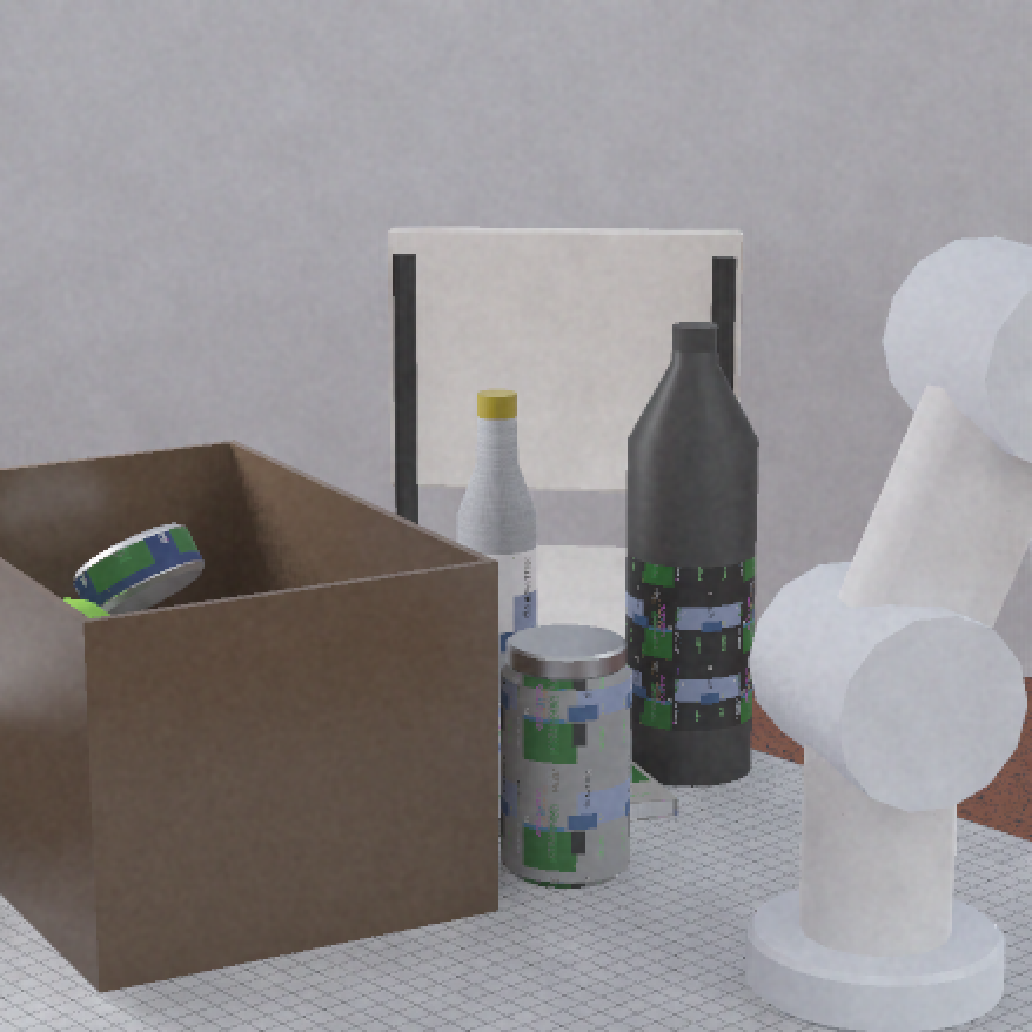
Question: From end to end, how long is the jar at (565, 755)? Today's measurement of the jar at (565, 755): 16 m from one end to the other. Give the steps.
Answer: 16 m can't be right, so I'll go by the picture.
Depth ≈ 167.9 cm
Edges: (566, 626), (566, 887)
Size in pixels = 887 - 626 = 261 px
Focal length ≈ 2710 px
Actual size = depth * size in pixels / focal length = 167.9 * 261 / 2710 = 16.2 cm
